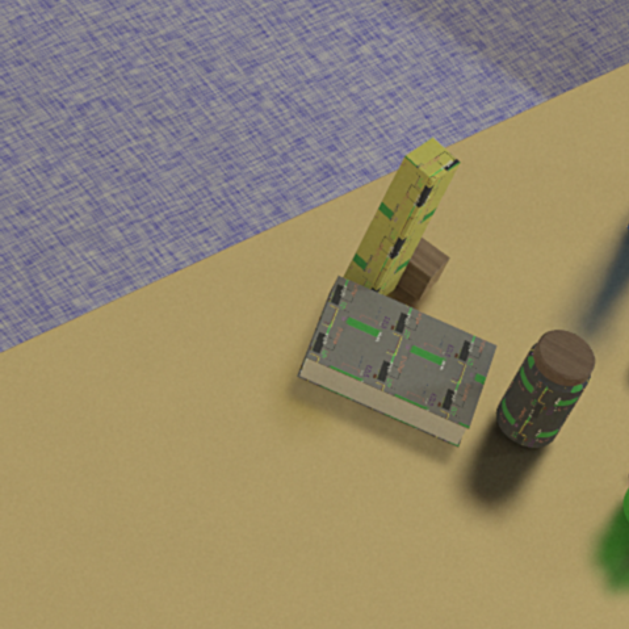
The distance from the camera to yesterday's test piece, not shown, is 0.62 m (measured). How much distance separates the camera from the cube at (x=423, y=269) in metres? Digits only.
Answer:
3.71
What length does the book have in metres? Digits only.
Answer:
0.17
